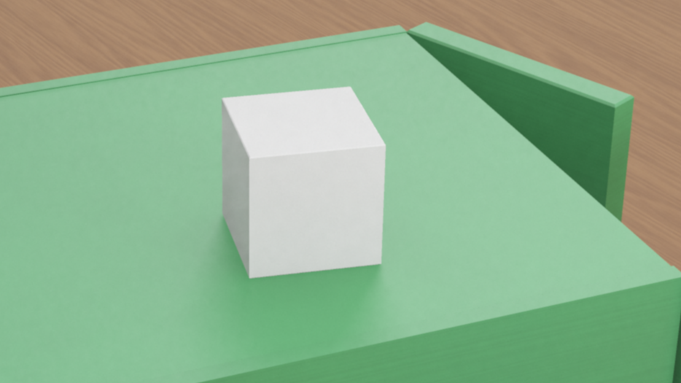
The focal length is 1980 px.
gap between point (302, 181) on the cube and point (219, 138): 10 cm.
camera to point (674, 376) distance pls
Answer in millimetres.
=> about 627mm
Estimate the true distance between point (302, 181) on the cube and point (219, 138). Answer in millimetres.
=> 100mm
